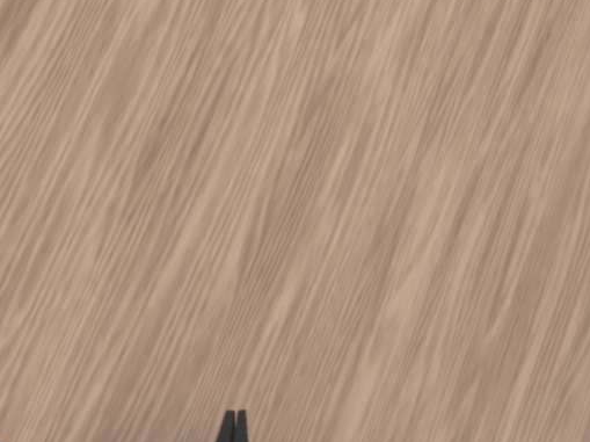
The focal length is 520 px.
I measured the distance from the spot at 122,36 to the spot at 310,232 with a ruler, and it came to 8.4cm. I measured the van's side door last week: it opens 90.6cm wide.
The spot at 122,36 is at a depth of 14.8cm.
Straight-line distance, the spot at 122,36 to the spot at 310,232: 8.4cm.
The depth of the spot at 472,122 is 20.1cm.
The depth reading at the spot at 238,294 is 16.7cm.
